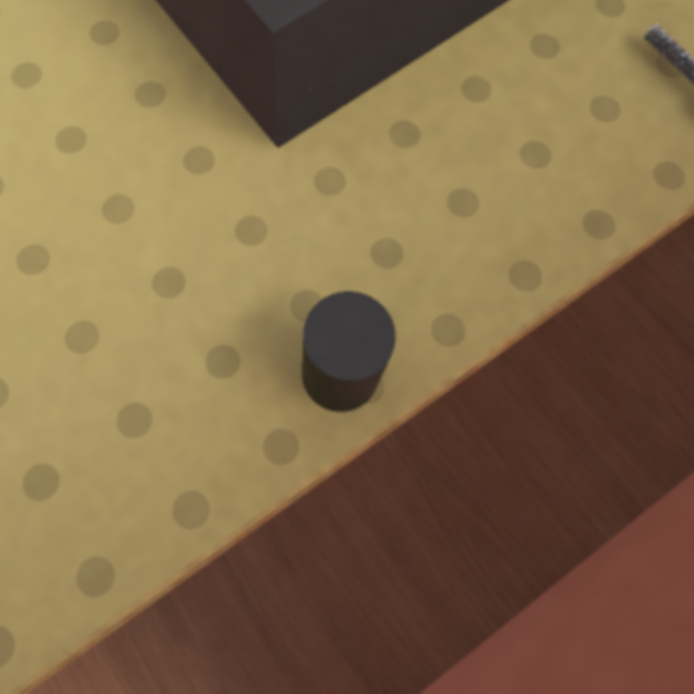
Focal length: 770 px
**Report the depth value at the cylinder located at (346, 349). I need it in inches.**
I'd estimate 9.6 in.

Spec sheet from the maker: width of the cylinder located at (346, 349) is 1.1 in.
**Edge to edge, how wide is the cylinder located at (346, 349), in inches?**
Based on your figure, 1.1 in.

